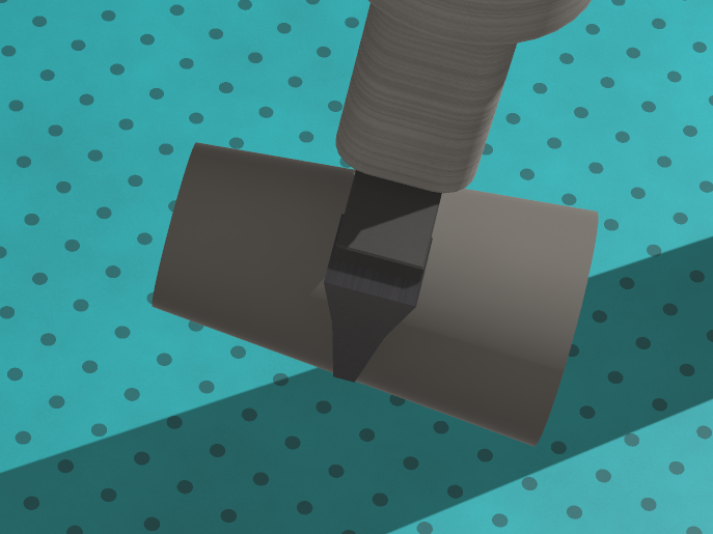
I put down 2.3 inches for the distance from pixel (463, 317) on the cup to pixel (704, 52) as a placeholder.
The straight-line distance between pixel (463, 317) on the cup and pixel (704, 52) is 20.2 inches.
